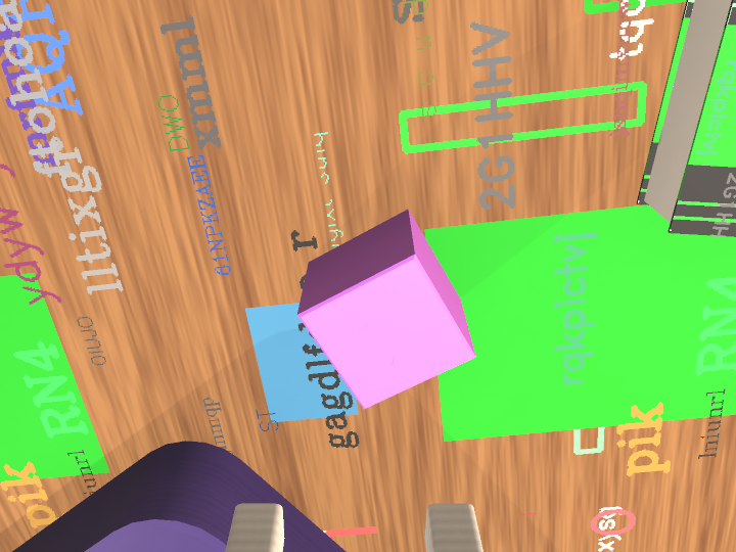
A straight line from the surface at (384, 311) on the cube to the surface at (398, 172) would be 5.2 centimeters long.
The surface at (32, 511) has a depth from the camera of 28.9 centimeters.
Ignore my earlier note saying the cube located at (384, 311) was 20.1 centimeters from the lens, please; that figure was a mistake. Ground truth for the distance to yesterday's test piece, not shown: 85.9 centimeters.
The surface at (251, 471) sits 27.6 centimeters from the camera.
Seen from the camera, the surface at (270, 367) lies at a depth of 25.5 centimeters.
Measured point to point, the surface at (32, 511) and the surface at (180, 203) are 16.7 centimeters apart.
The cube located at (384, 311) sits 19.7 centimeters from the camera.
